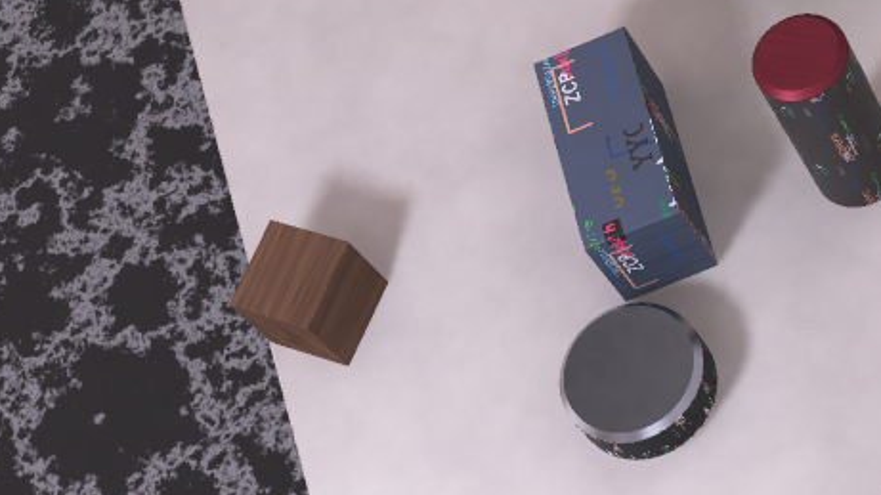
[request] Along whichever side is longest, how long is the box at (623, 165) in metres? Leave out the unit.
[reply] 0.15
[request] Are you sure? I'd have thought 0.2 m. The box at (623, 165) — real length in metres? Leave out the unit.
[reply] 0.15
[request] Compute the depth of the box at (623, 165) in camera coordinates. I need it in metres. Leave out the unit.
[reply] 1.43
